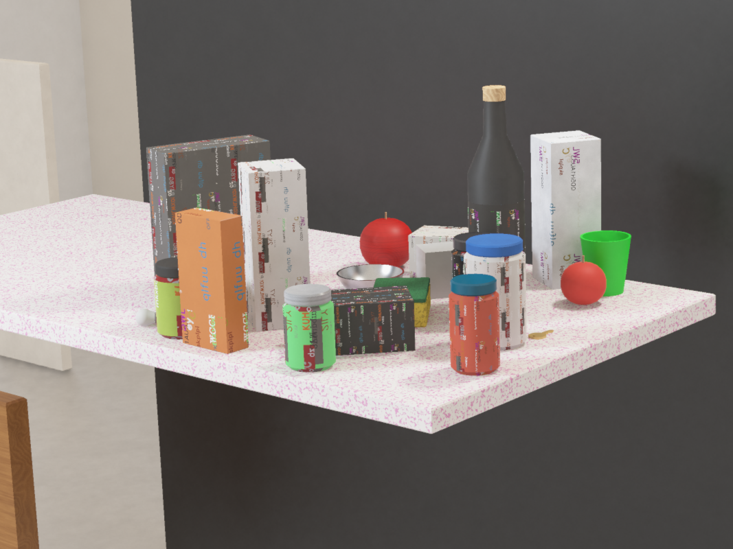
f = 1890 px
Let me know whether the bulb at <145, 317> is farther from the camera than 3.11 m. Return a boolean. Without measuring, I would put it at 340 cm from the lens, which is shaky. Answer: false
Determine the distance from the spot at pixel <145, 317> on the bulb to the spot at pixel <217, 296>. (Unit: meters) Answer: 0.18 m
